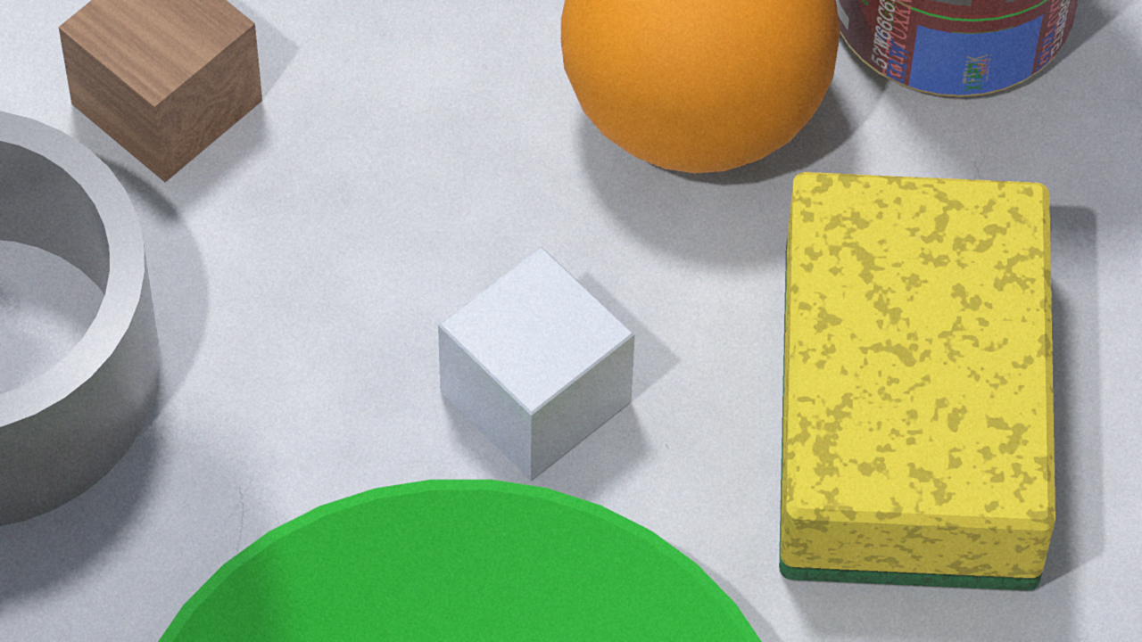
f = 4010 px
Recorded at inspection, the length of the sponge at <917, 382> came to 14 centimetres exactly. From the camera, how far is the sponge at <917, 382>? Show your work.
True span ≈ 14.0 cm, as given
Edges: (916, 585), (924, 177)
Span in pixels = √((924 - 916)² + (585 - 177)²) = 408 px
Depth = focal length × true span / span in pixels = 4010 × 14.0 / 408 = 137.6 cm
